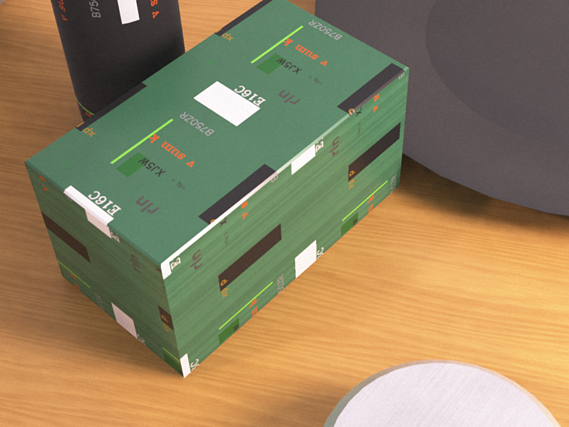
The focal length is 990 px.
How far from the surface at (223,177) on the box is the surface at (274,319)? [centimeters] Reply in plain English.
Just about 7.3 cm.
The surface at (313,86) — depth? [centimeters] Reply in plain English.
Approximately 37.7 cm.
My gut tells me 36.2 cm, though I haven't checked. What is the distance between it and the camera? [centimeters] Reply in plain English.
It's 37.7 cm away.
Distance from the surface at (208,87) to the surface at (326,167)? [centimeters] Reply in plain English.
About 5.5 cm apart.
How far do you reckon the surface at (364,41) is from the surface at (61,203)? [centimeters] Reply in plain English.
Around 19 cm, point to point.
